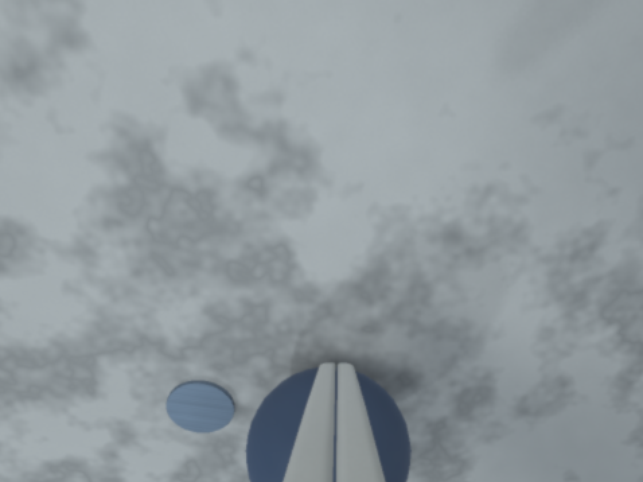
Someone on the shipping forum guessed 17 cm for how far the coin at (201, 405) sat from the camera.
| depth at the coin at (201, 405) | 20 cm. |
